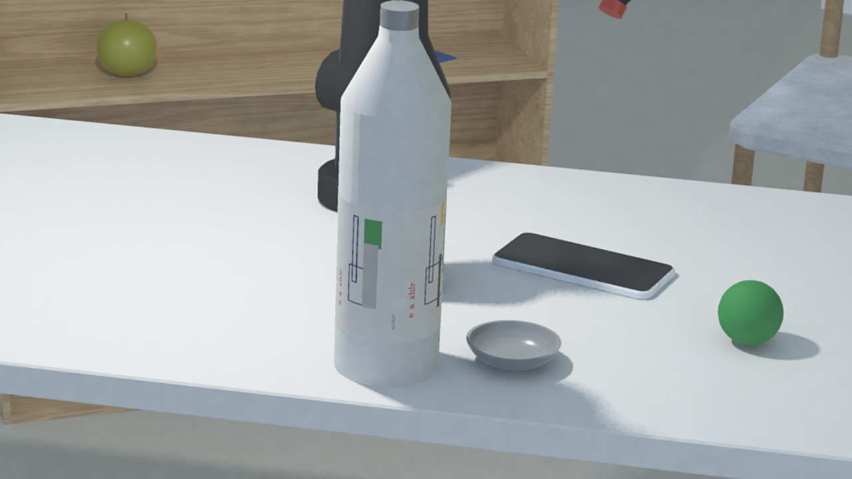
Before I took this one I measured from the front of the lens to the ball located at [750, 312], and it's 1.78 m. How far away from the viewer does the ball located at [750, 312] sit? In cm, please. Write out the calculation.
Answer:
Depth = 178.0 cm, as given
So the depth is 178.0 cm.
